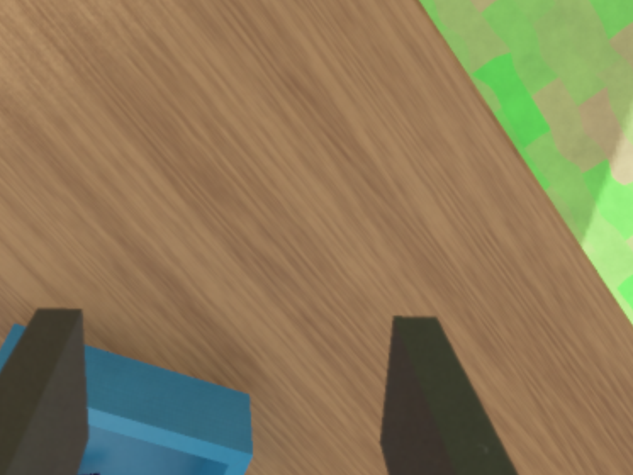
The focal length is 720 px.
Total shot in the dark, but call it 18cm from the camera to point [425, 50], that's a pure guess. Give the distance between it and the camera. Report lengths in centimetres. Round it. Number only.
24
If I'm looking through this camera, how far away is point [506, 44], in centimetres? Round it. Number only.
98
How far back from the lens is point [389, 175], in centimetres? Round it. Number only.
25
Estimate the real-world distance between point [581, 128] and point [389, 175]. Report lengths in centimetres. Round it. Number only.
87
